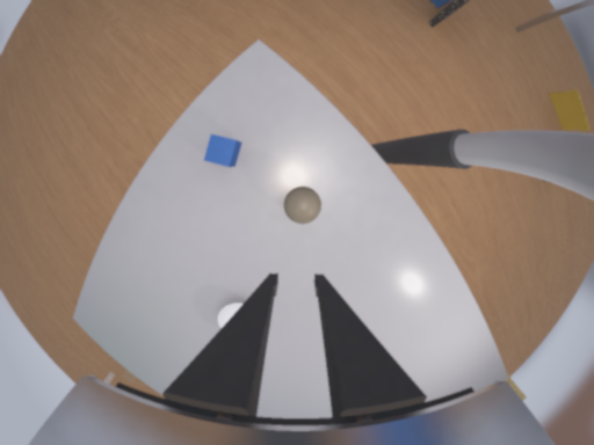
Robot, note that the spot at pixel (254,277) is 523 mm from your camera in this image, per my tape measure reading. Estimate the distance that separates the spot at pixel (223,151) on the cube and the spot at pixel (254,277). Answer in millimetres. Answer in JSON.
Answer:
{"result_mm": 288}
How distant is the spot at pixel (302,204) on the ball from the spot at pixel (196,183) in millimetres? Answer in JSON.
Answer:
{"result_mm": 237}
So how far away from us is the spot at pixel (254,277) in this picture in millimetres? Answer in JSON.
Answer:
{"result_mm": 523}
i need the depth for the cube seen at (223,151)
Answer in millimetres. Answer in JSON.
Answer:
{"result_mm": 402}
